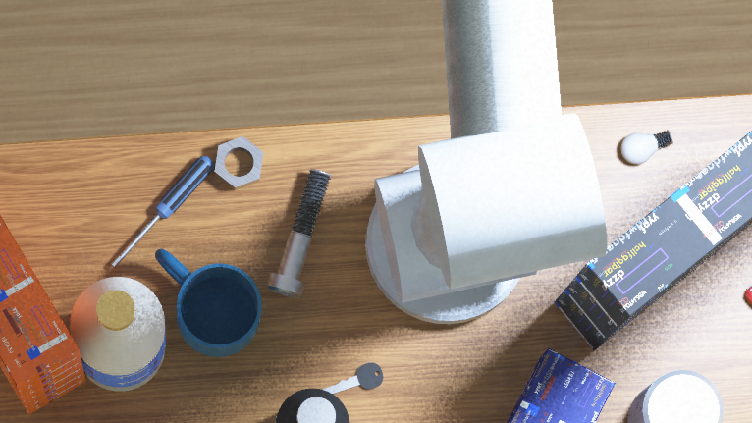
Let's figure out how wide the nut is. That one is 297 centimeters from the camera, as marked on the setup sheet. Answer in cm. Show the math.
Distance from the camera = 297.0 cm (given)
Edge pixels: (216, 159), (260, 166)
Apparent size = sqrt((260 - 216)**2 + (166 - 159)**2) = 45 px
Focal length ~ 4290 px
True size = distance from the camera * apparent size / focal length = 297.0 * 45 / 4290 = 3.1 cm
